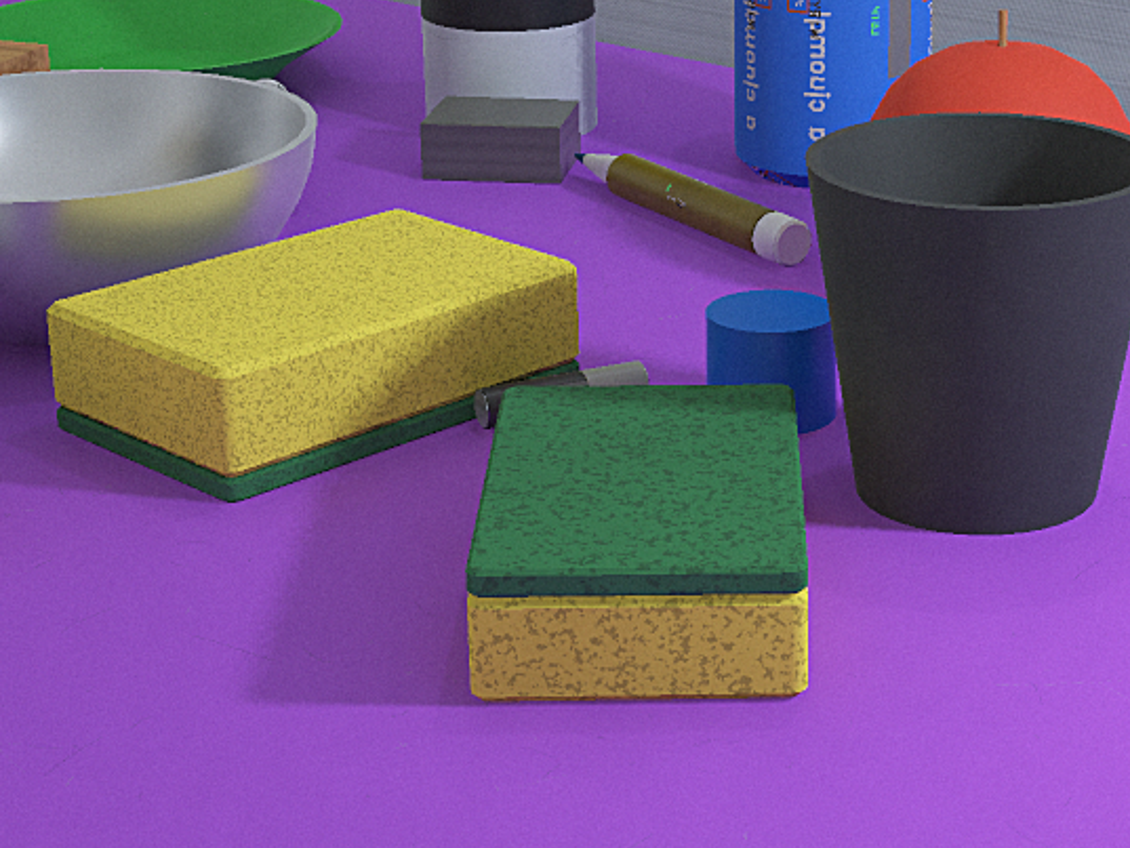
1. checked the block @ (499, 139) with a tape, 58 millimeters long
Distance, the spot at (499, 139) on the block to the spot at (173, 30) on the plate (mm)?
257 millimeters
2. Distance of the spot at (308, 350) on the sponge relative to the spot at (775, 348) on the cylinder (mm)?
126 millimeters
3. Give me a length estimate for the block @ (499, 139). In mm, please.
58 millimeters
